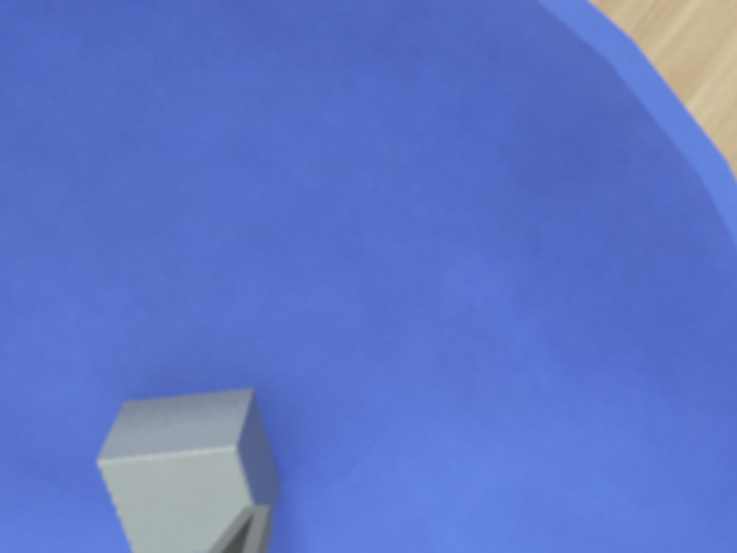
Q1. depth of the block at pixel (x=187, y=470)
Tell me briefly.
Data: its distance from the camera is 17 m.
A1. 17 m can't be right. It looks like about 17 cm.

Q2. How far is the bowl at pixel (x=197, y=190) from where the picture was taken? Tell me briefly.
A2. It's about 16 cm away.

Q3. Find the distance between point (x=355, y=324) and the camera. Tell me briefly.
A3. It's roughly 17 cm from the lens.

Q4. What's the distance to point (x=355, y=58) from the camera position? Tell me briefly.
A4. Its depth is about 14 cm.

